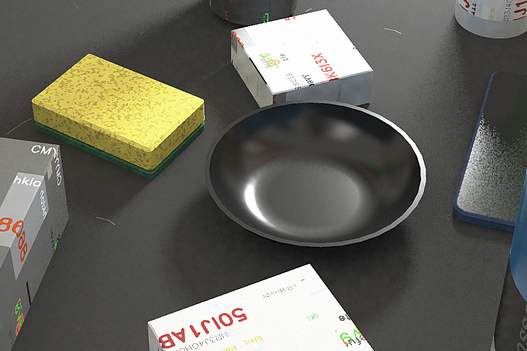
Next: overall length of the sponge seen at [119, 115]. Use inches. It's 3.9 in long.
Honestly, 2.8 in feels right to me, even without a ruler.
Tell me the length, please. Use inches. close to 3.9 in
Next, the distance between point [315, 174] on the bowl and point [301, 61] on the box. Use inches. ~3.5 in
